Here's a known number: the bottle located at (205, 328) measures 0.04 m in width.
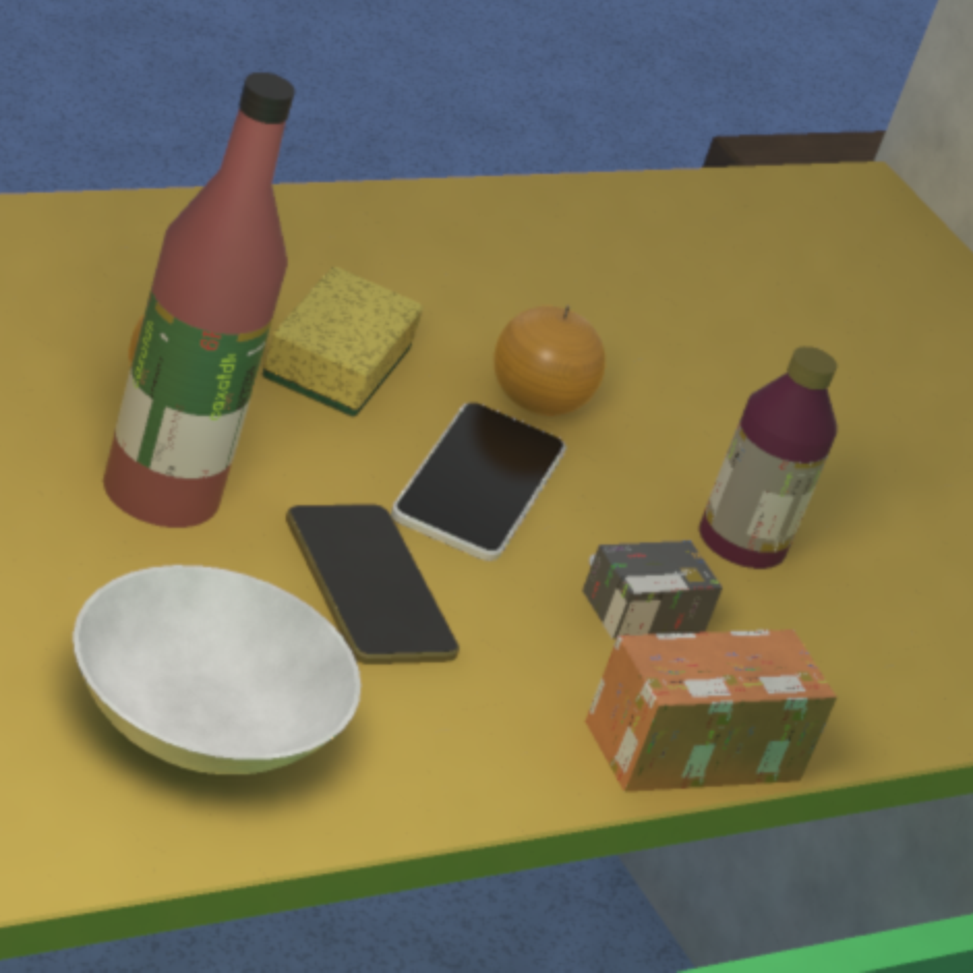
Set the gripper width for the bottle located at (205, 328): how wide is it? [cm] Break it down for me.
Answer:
Physical size = 4.0 cm, as given
Answer: 4.0 cm
